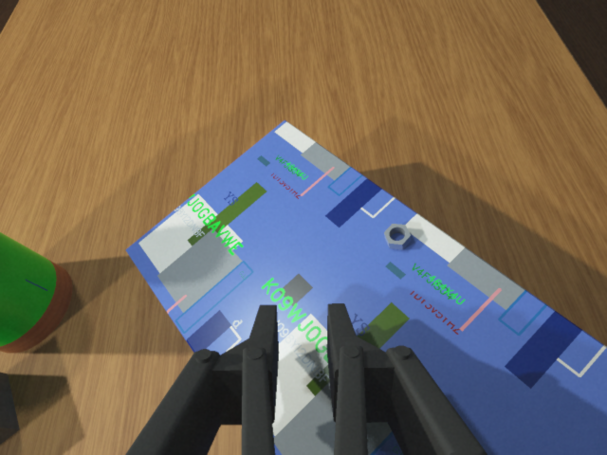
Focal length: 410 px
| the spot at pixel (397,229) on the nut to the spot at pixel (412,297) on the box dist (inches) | 1.2 |
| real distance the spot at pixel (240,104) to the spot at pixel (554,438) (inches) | 11.8 |
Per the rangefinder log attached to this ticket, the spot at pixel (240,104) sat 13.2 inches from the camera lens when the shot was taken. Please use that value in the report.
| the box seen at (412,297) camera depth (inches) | 6.3 |
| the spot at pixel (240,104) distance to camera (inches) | 13.2 |
